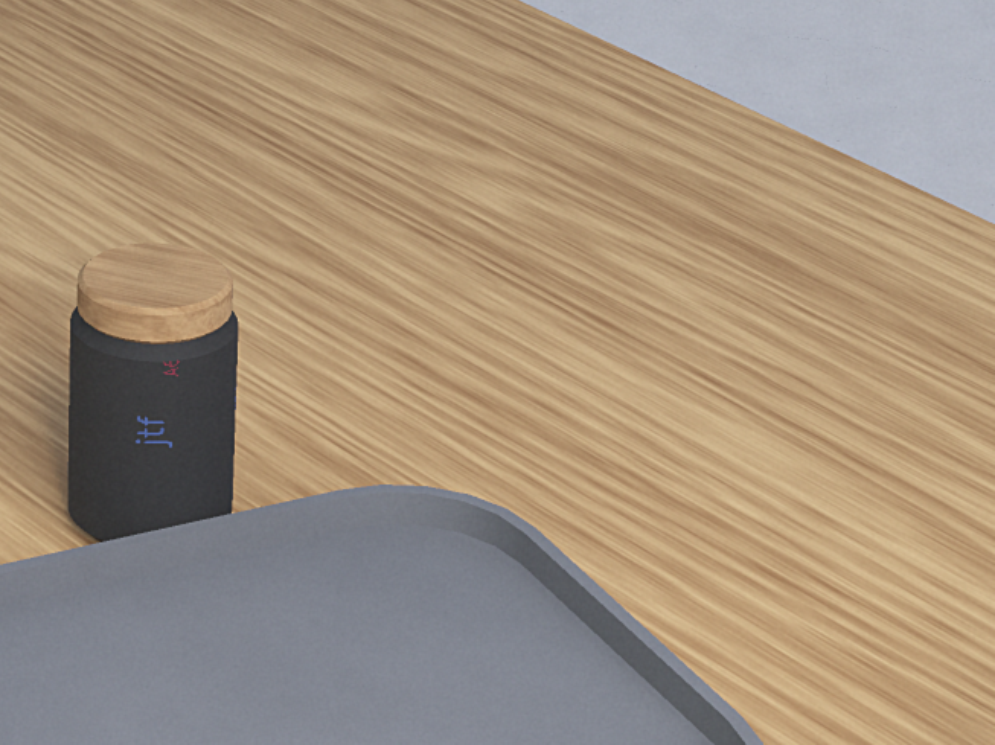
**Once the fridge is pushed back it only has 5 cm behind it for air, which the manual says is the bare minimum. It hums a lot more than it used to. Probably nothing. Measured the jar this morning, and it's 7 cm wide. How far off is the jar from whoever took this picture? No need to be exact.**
The camera is 163 cm from the jar.

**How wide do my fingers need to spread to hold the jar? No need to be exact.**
The answer is 7 cm.

